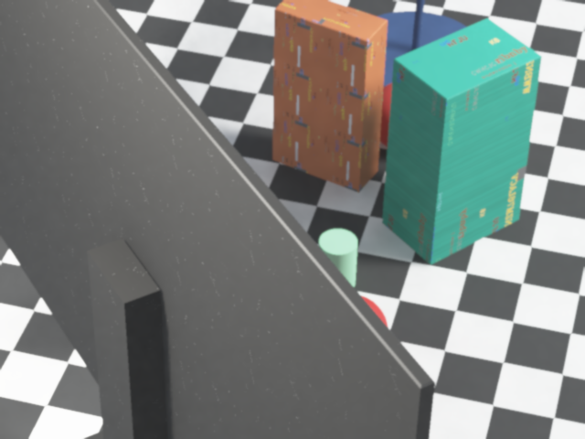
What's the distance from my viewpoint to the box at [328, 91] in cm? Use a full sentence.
The camera sees the box at [328, 91] at a depth of 150.7 cm.

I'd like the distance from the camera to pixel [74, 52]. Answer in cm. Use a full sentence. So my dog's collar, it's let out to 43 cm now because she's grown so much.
Relative to the camera, pixel [74, 52] sits at a depth of 106.3 cm.

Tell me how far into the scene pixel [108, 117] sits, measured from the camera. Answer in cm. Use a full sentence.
Measured from the camera, pixel [108, 117] is 104.5 cm away.

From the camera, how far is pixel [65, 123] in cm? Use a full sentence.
Pixel [65, 123] is at a depth of 113.1 cm.

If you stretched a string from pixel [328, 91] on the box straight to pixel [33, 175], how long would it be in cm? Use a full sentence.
In the real scene, pixel [328, 91] on the box and pixel [33, 175] are separated by 35.4 cm, point to point.

